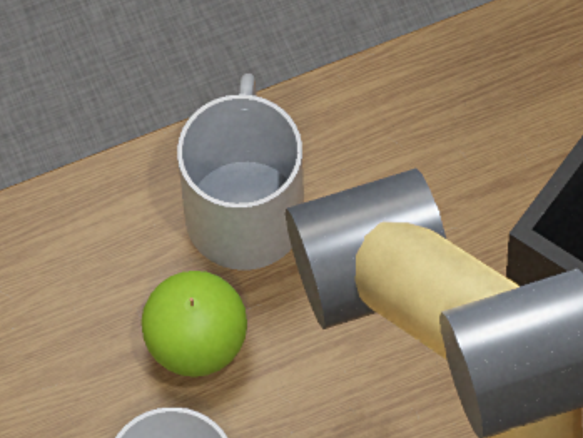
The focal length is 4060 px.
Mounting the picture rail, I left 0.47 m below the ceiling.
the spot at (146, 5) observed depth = 4.06 m
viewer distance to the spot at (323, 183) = 3.05 m
